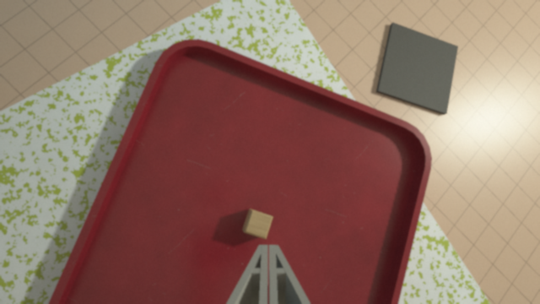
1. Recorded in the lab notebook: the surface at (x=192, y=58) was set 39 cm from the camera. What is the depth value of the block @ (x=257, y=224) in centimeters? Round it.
about 35 cm
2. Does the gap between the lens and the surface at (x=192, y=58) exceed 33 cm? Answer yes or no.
yes
